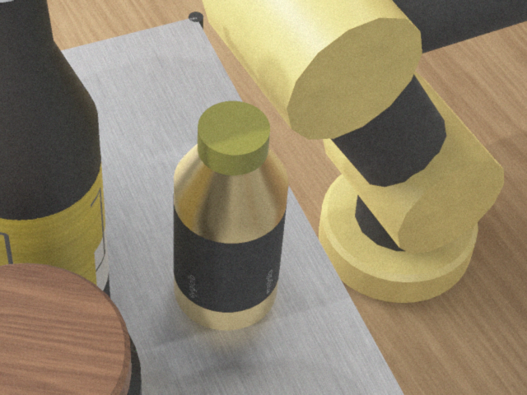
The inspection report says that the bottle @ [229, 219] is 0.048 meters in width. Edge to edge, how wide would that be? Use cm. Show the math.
Physical size = 4.8 cm (from the question)
Answer: 4.8 cm
